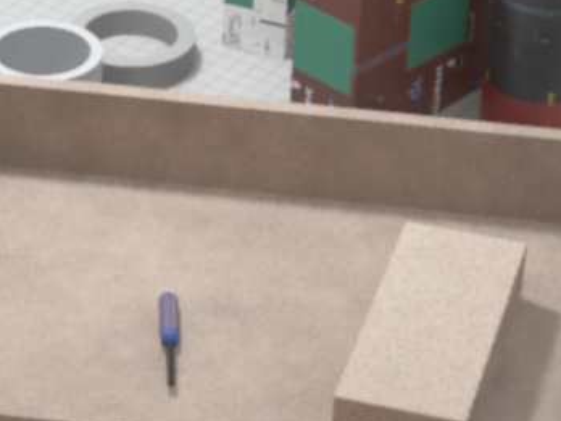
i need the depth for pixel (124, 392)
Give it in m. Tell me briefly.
The camera sees pixel (124, 392) at a depth of 1.83m.

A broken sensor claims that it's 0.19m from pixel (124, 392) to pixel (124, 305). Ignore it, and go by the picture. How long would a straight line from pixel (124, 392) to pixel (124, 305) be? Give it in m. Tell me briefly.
A string stretched from pixel (124, 392) to pixel (124, 305) would measure 0.1m.

